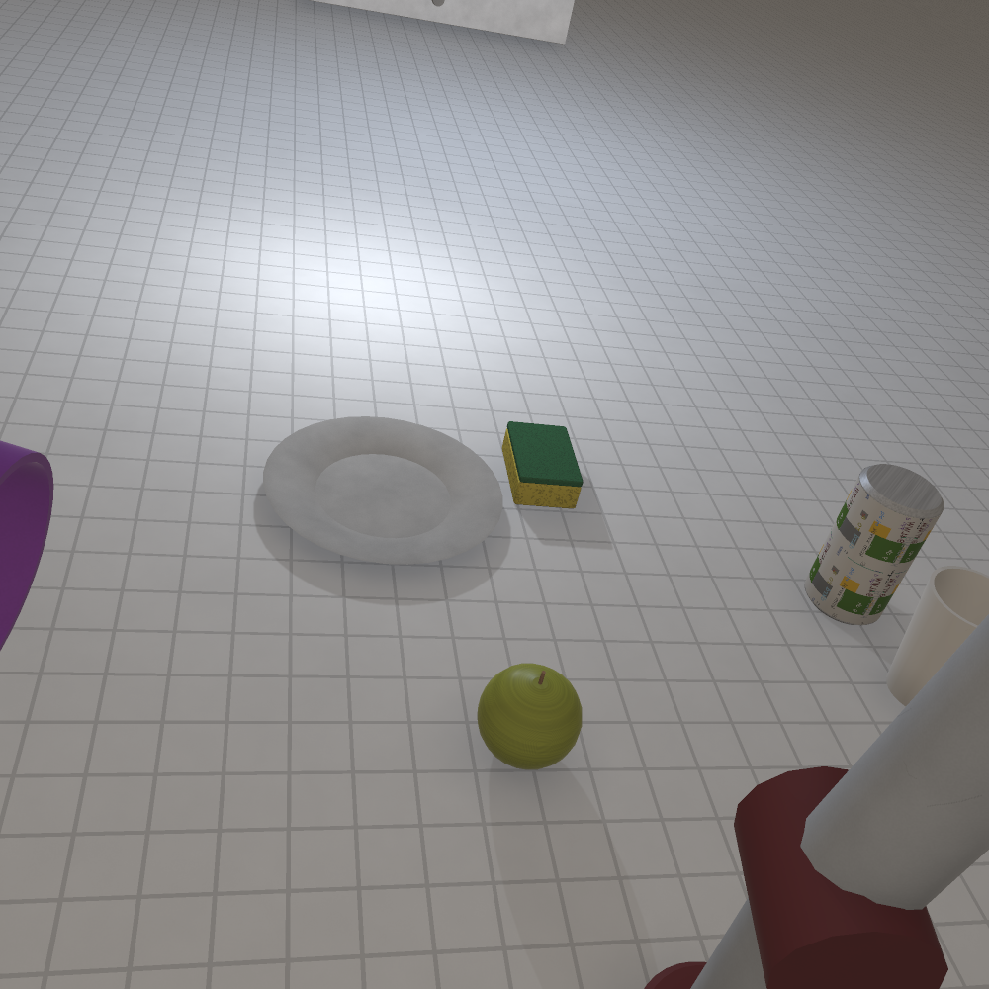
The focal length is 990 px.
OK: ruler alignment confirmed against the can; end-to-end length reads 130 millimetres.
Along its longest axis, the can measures 130 millimetres.
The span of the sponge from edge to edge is 63 millimetres.
